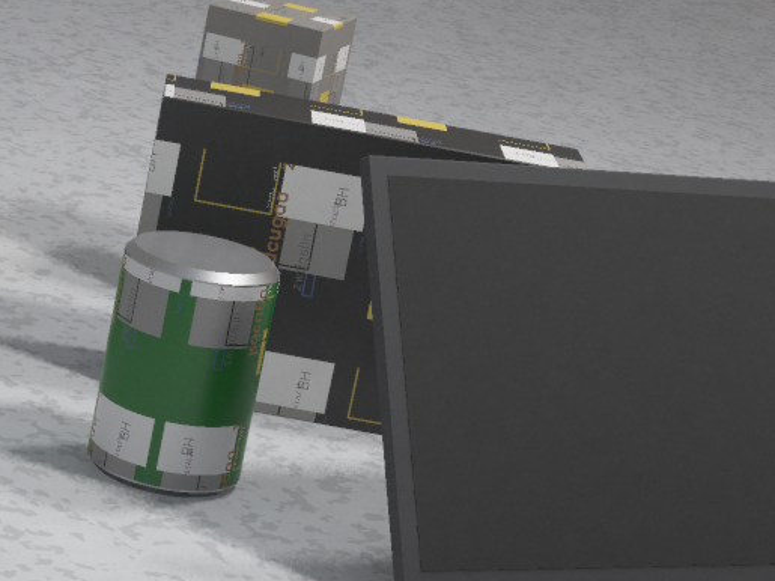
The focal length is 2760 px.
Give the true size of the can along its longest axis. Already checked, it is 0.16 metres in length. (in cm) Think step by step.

True size = 16.0 cm, as given
Answer: 16.0 cm
